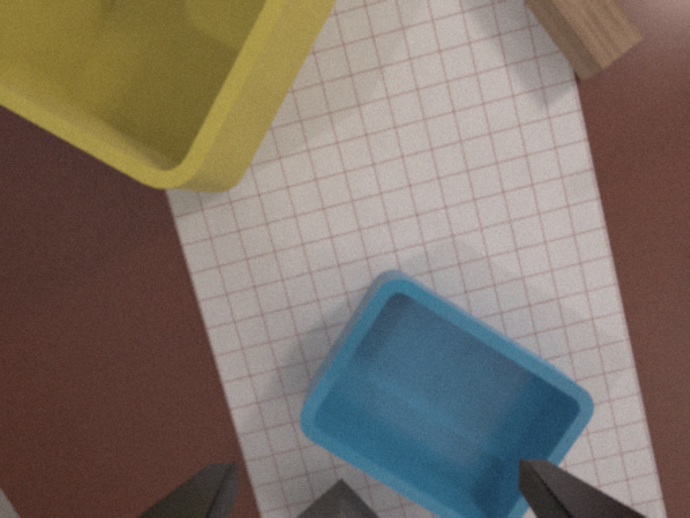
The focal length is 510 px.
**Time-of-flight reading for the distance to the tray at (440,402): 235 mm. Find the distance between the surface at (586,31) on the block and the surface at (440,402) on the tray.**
167 mm

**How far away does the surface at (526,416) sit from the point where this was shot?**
235 mm

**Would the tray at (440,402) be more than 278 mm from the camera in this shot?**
nope

